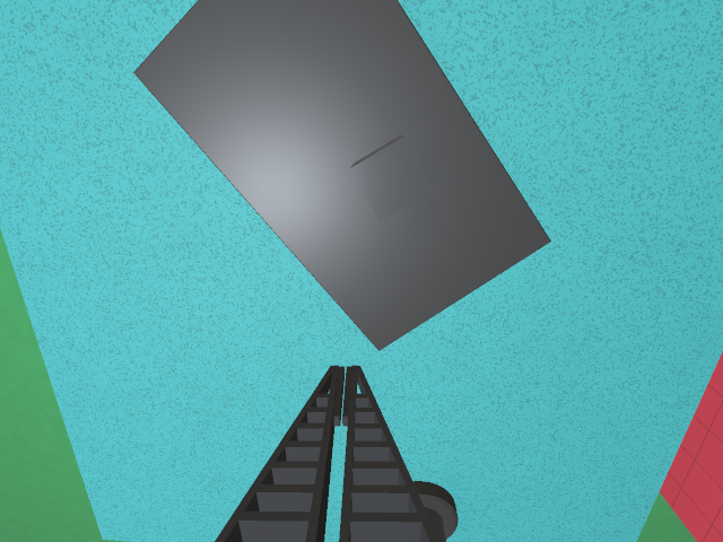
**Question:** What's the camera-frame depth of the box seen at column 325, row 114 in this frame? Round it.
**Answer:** 23 cm

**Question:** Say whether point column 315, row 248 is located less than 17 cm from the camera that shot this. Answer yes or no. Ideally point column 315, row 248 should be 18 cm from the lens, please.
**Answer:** No

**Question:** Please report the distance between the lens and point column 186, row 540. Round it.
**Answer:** 50 cm

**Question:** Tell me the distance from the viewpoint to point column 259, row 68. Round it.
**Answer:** 22 cm

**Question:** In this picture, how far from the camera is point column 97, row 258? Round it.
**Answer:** 36 cm

